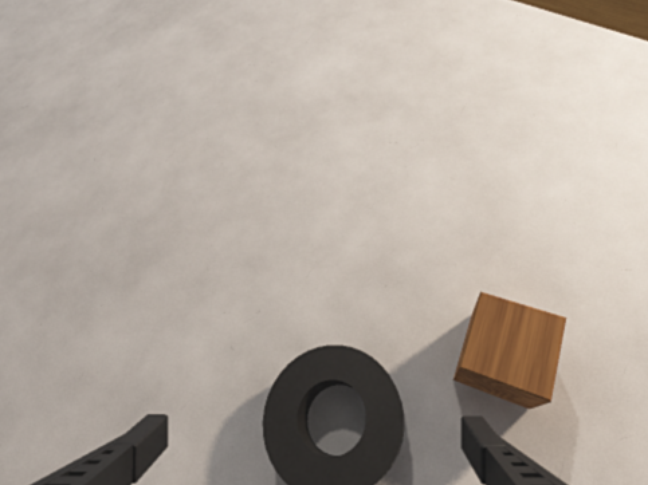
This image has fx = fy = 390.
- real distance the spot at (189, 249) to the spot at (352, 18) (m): 0.245
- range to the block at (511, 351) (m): 0.155
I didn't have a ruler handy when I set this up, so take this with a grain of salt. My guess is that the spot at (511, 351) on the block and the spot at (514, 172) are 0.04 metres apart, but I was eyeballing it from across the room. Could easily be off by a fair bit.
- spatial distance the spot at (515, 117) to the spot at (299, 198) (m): 0.155
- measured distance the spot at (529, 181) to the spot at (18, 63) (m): 0.499
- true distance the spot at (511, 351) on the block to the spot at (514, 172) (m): 0.126
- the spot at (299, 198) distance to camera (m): 0.261
